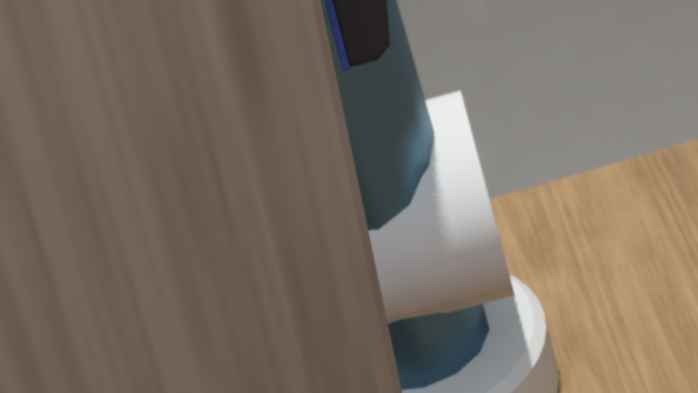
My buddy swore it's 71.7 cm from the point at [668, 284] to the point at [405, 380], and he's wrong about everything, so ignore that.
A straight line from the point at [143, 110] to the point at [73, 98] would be 0.8 cm long.
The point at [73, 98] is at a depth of 19.4 cm.
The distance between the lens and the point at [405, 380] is 66.8 cm.
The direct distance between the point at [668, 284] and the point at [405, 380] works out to 13.6 cm.
